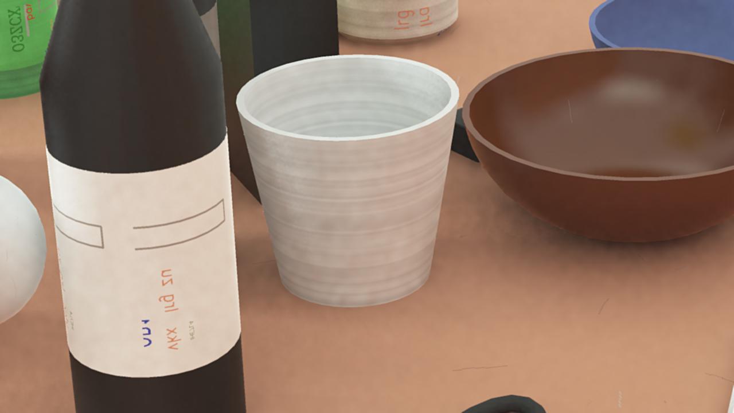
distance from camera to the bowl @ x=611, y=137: 935 millimetres.
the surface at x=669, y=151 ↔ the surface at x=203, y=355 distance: 300 millimetres.
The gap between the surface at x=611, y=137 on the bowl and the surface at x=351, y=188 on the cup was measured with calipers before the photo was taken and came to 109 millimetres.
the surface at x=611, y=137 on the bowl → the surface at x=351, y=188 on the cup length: 109 millimetres.
